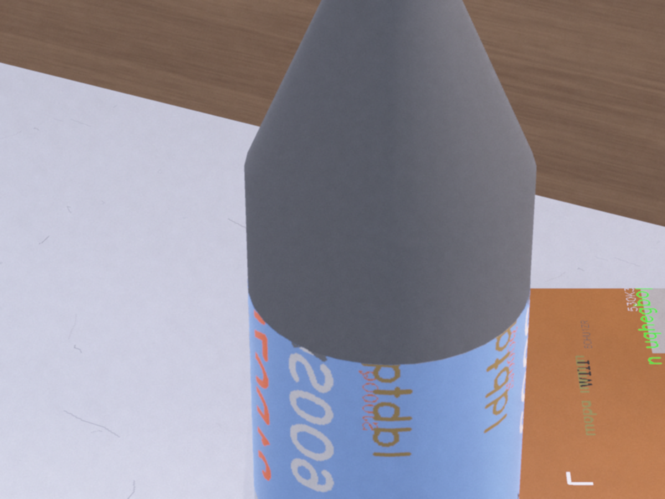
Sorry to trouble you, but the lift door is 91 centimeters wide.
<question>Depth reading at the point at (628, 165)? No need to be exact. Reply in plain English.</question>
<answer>125 centimeters.</answer>
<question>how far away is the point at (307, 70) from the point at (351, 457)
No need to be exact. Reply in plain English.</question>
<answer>It comes to 11 centimeters.</answer>
